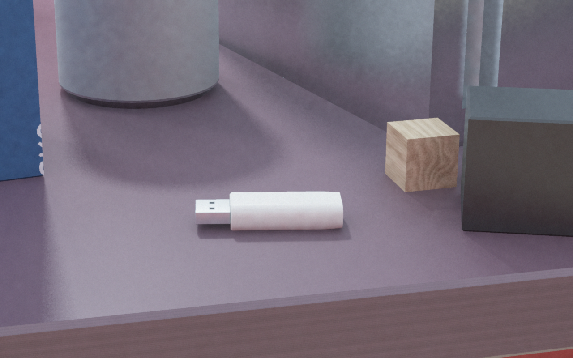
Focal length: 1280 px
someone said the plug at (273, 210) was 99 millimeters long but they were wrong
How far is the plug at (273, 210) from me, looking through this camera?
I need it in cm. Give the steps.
Real size: about 5.0 cm
Edges: (195, 212), (342, 210)
Apparent size = sqrt((342 - 195)^2 + (212 - 210)^2) = 147 px
Distance from the camera = focal length * real size / apparent size = 1280 * 5.0 / 147 = 43.5 cm
